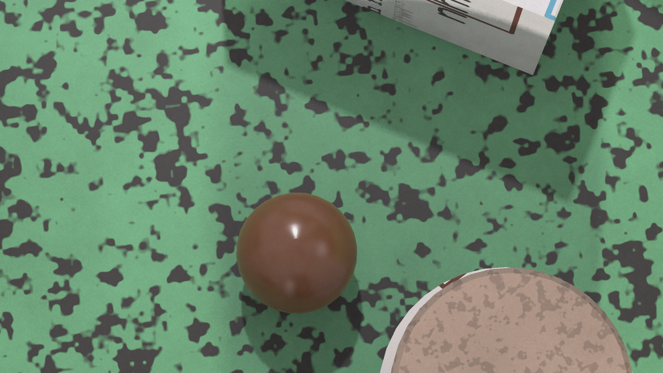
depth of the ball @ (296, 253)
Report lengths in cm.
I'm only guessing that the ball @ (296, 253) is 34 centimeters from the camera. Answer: 67
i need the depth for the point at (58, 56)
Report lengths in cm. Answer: 72.8
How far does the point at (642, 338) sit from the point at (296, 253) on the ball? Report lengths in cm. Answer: 13.4
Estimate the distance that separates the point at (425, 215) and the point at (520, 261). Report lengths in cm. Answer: 3.8
